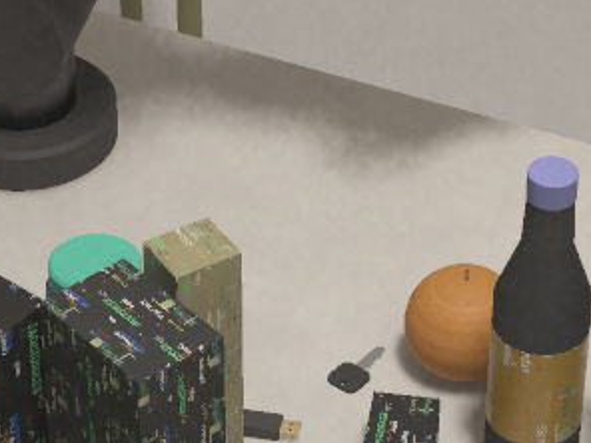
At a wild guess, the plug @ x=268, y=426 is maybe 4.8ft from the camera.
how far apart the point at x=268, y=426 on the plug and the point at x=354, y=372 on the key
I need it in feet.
Estimated: 0.3ft.

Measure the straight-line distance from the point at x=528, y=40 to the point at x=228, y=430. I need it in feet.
Straight line: 6.4ft.

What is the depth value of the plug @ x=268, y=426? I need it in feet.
Close to 5.9ft.

